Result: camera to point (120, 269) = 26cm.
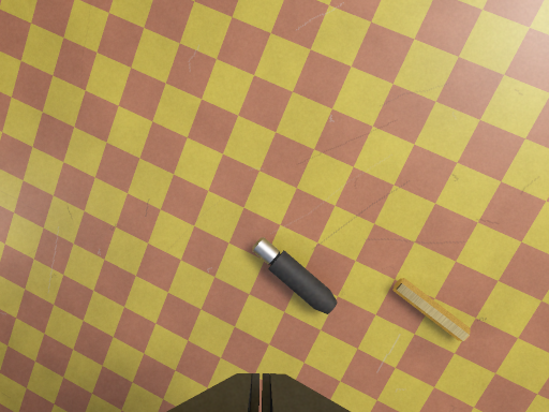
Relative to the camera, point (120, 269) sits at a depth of 26cm.
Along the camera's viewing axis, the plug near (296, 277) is 22.3cm out.
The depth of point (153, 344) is 26.3cm.
